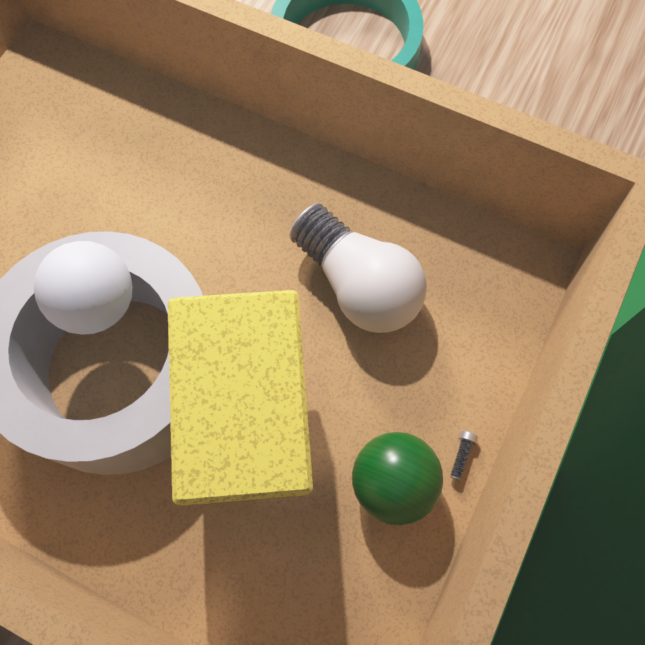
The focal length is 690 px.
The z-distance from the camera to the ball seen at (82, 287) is 0.3 metres.
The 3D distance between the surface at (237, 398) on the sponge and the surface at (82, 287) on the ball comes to 0.08 metres.
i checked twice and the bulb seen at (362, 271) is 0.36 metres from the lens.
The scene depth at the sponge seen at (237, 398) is 0.3 metres.
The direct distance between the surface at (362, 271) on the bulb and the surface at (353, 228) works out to 0.07 metres.
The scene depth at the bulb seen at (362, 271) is 0.36 metres.
